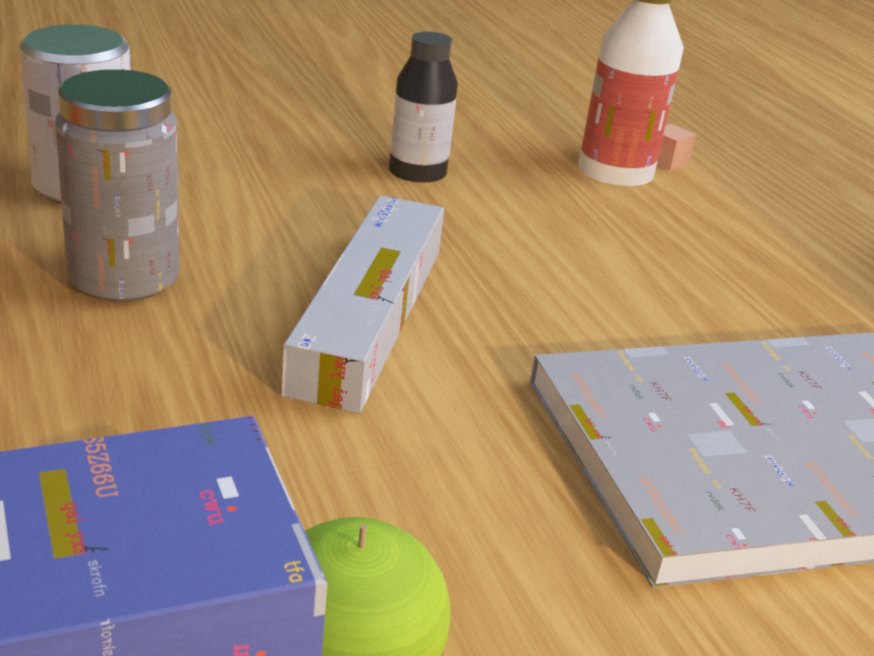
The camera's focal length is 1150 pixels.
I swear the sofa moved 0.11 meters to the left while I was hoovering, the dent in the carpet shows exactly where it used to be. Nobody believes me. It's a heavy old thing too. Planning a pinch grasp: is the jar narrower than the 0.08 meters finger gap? yes
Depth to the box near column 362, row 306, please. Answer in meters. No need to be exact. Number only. 0.66
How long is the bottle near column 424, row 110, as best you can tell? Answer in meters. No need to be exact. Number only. 0.11
